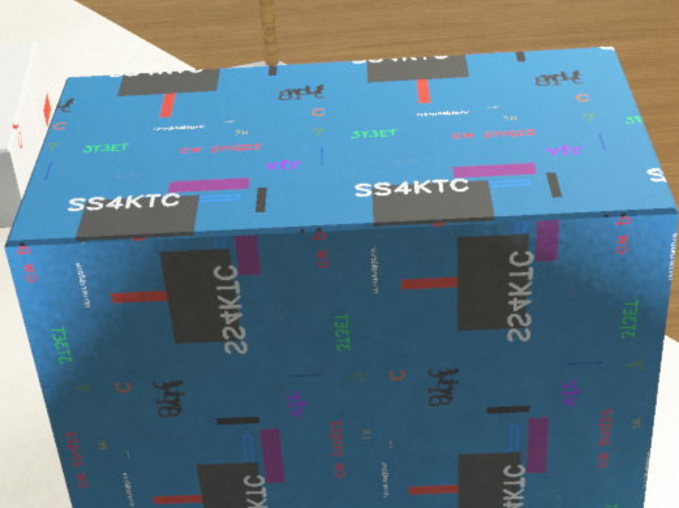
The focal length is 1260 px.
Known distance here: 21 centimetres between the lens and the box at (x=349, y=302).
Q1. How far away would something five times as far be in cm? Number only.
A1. 105

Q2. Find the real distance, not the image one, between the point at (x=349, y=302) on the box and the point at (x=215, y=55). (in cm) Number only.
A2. 317

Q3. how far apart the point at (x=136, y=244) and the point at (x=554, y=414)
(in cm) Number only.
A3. 8

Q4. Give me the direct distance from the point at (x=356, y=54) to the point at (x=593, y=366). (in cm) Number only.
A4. 311

